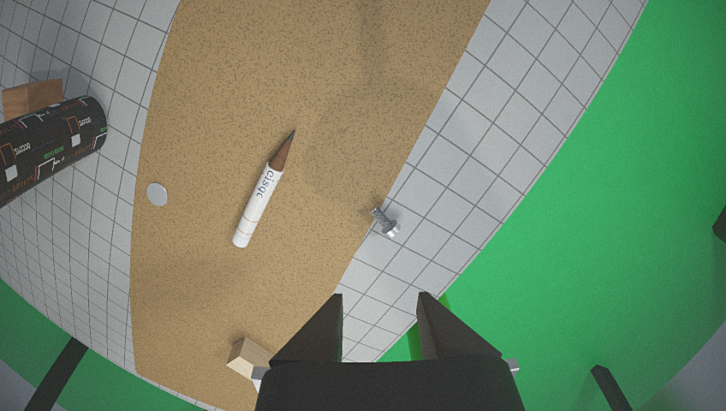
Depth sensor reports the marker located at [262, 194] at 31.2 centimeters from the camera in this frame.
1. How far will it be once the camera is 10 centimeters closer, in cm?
21.2 centimeters
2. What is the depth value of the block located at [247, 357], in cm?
roughly 40.3 centimeters
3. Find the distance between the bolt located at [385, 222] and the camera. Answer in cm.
roughly 33.2 centimeters
